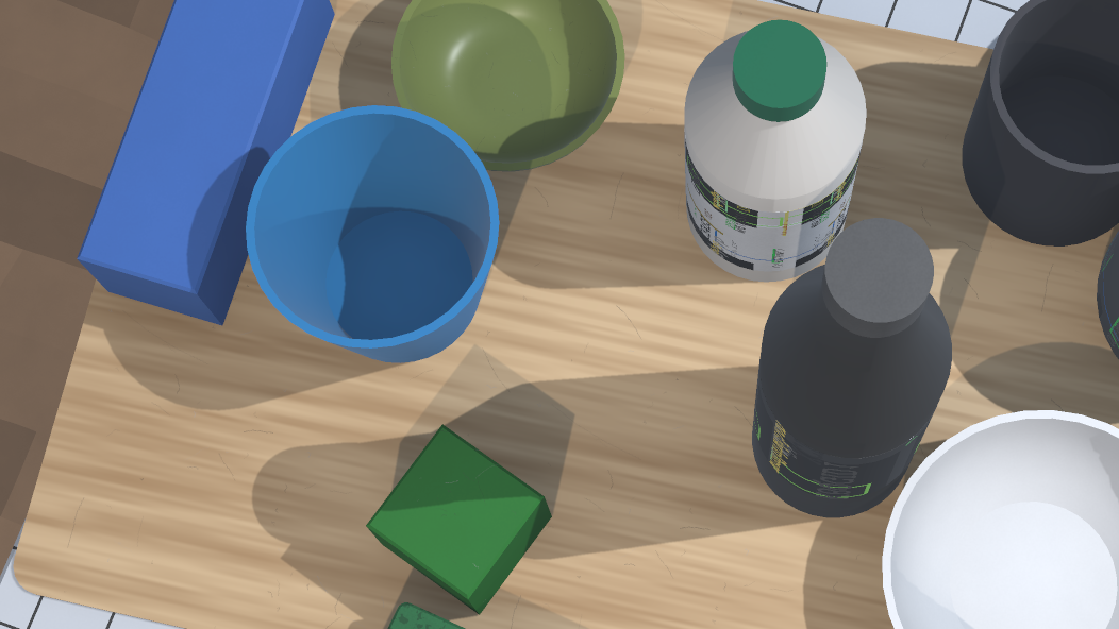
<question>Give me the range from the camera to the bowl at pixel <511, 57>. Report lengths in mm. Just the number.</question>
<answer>885</answer>
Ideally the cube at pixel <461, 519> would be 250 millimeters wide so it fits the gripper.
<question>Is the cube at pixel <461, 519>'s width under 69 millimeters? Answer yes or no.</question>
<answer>yes</answer>
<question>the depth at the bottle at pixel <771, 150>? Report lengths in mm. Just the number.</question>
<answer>752</answer>
